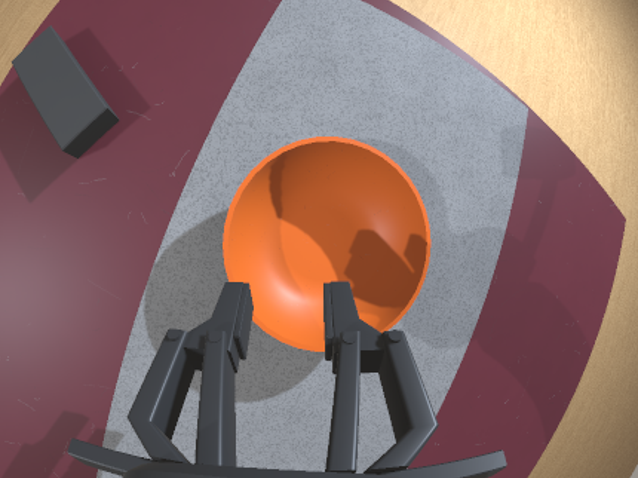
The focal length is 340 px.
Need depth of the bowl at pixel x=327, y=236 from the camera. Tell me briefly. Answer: Estimated at 9 inches.
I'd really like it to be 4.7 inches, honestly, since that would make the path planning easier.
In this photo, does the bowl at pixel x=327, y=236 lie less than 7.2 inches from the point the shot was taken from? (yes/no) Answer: no
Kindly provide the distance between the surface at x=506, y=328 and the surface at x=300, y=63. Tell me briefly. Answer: approx 11.4 inches
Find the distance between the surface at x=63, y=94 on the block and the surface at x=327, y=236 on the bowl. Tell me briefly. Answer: roughly 8.1 inches
